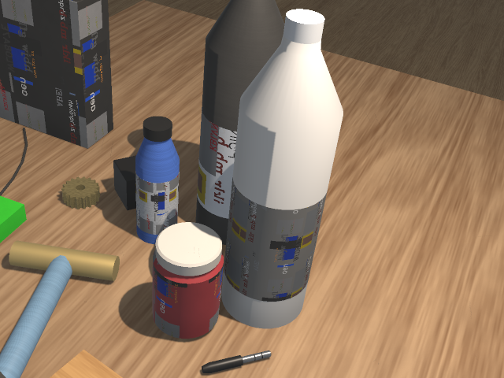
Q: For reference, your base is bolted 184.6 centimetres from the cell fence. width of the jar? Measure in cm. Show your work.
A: Distance ≈ 57.9 cm
Edges: (153, 280), (221, 280)
Span in pixels = 221 − 153 = 68 px
Focal length ≈ 620 px
Physical span = distance × span in pixels / focal length = 57.9 × 68 / 620 = 6.4 cm
